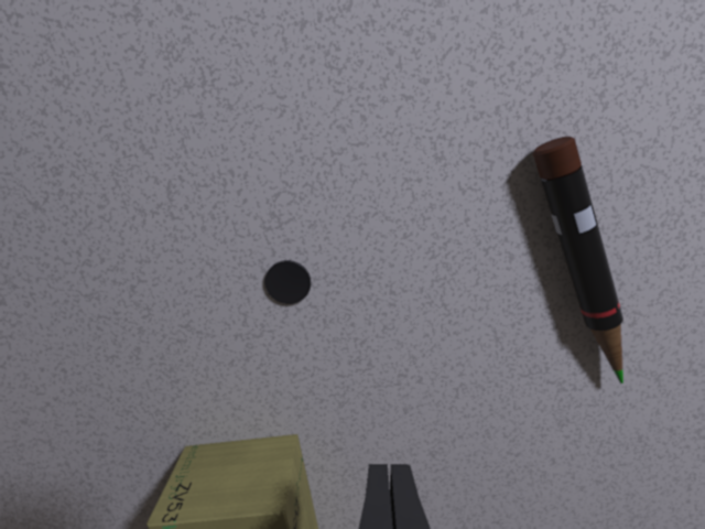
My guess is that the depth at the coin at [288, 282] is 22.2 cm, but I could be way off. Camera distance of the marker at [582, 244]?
17.1 cm.
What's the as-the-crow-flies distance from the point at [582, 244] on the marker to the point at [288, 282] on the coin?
12.5 cm.
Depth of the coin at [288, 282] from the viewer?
19 cm.
